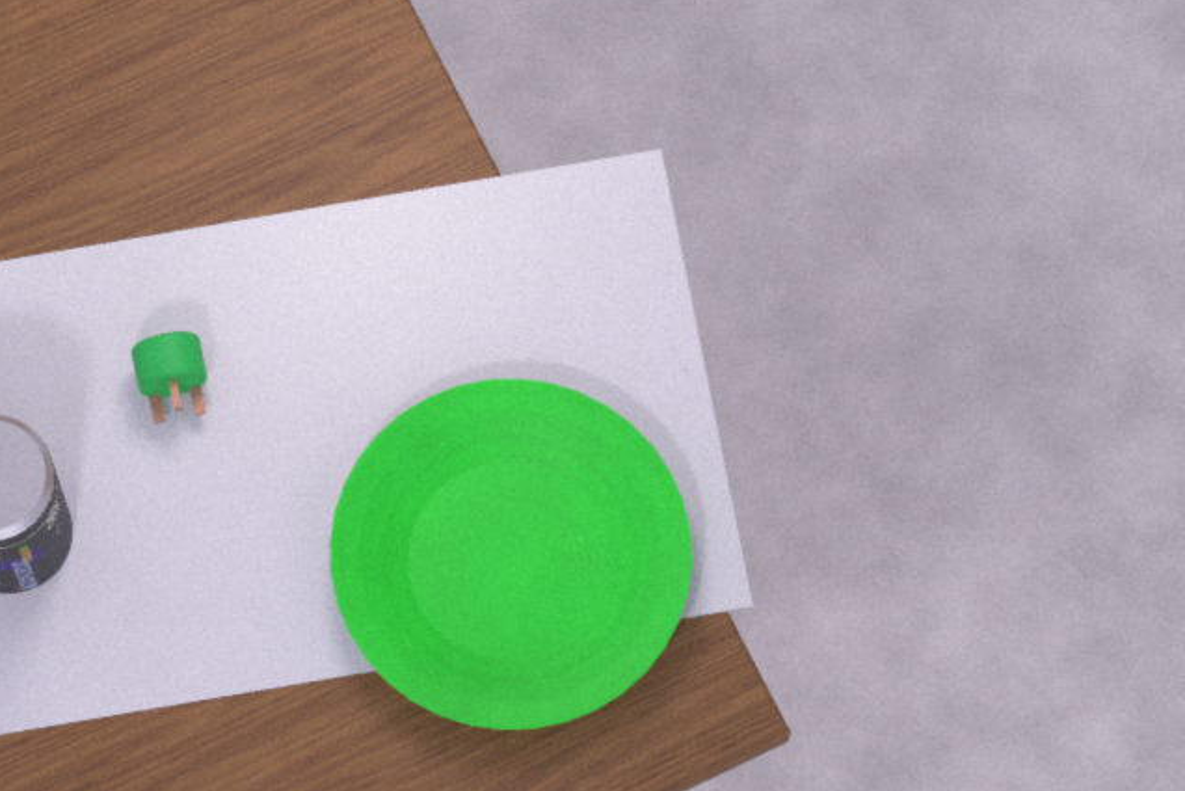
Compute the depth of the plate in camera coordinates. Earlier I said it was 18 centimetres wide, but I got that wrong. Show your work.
Real span ~ 18.7 cm
Opposite edges: (330, 553), (691, 553)
Apparent span = 691 - 330 = 361 px
Focal length ~ 4420 px
Depth = focal length * real span / apparent span = 4420 * 18.7 / 361 = 229.0 cm
